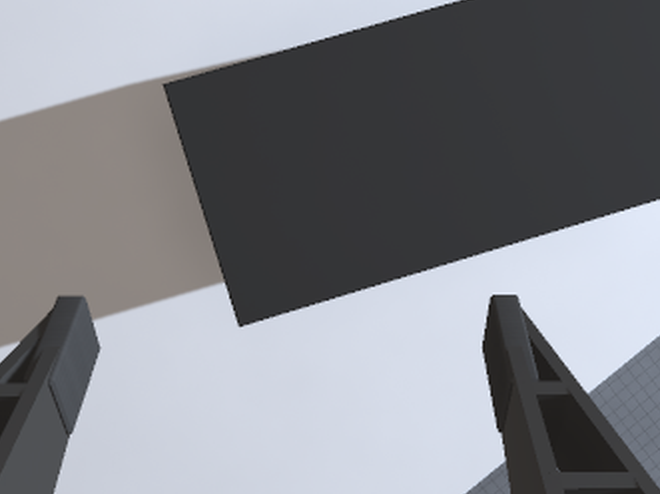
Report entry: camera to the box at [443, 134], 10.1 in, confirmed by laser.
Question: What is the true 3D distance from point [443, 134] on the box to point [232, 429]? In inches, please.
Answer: 7.2 in

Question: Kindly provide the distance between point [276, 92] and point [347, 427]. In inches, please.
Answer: 7.1 in

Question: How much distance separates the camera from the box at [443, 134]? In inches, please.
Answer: 10.1 in

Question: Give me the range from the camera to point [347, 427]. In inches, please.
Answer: 14.4 in

